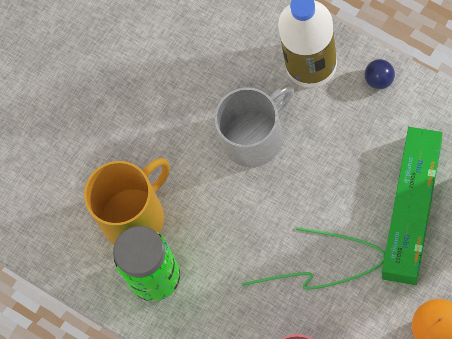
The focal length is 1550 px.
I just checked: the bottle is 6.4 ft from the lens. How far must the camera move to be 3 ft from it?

3.4 ft

